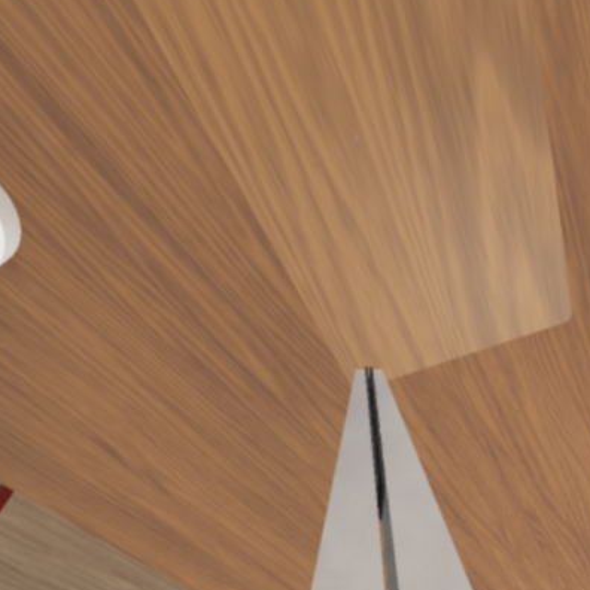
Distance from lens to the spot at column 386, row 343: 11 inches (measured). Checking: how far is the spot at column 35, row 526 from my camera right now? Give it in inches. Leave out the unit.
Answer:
57.6
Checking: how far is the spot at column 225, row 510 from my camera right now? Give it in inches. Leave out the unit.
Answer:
15.5
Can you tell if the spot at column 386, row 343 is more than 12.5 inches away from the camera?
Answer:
no
